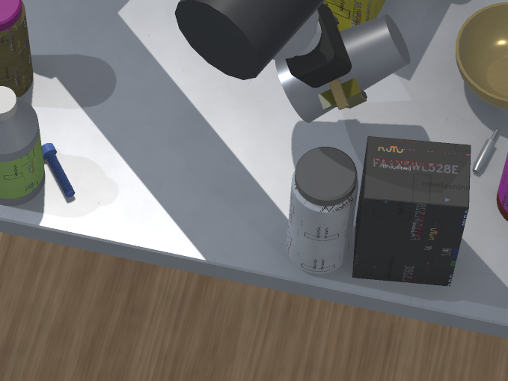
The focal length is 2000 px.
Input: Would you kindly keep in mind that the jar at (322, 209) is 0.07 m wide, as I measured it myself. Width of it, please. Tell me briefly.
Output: 0.07 m
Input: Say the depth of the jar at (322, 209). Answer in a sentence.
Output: The camera is 2.15 m from the jar at (322, 209).
